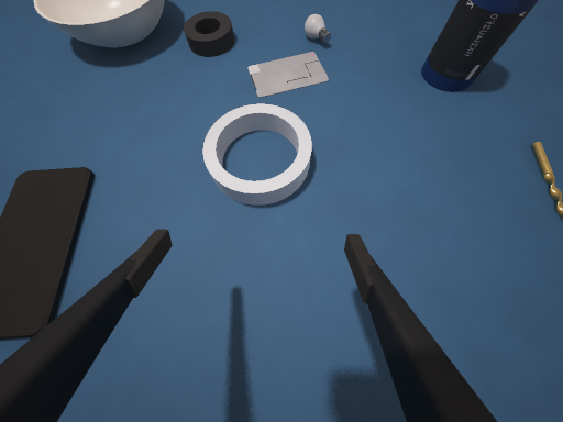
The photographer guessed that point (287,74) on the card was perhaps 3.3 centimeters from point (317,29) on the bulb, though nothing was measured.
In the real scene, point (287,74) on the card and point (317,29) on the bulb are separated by 6.8 centimeters, point to point.
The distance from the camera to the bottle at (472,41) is 22.1 centimeters.
